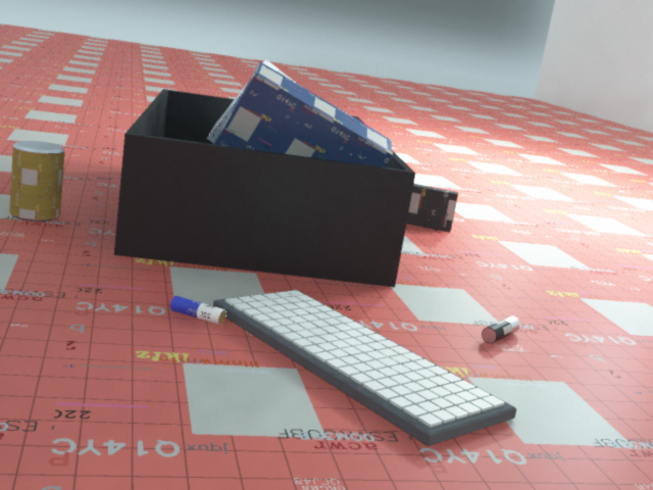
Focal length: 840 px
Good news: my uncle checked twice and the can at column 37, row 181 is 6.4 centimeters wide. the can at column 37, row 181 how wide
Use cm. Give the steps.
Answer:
True span ≈ 6.4 cm (from the question)
Answer: 6.4 cm
